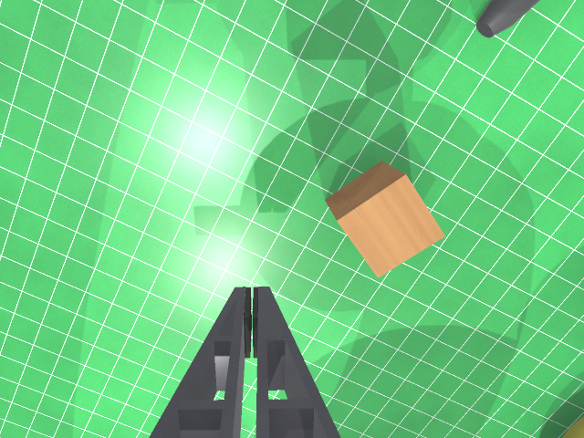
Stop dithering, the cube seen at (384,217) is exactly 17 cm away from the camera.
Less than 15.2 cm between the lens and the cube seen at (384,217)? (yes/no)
No
